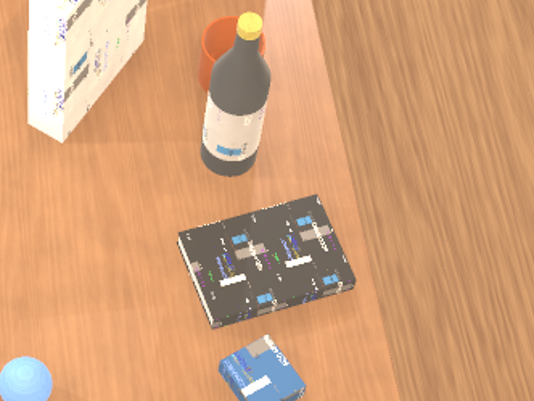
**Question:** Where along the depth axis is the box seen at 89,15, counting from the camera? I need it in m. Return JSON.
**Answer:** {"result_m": 2.52}

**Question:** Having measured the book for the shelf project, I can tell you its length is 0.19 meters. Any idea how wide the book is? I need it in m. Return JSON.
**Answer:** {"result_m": 0.13}

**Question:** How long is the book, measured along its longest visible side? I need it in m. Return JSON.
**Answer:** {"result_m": 0.19}

